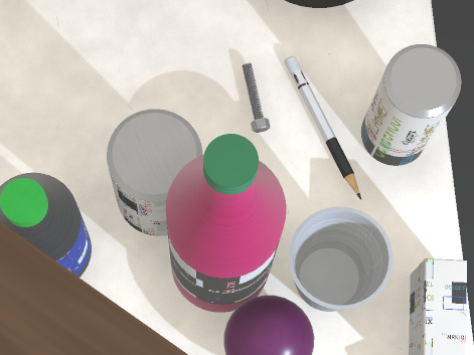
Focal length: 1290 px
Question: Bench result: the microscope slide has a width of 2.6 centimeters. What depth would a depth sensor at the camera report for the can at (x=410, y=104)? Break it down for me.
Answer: Actual span ≈ 5.0 cm
Edge pixels: (377, 88), (442, 121)
Apparent span = √((442 − 377)² + (121 − 88)²) = 73 px
Distance from the camera = focal length × actual span ÷ apparent span = 1290 × 5.0 ÷ 73 = 88.4 cm
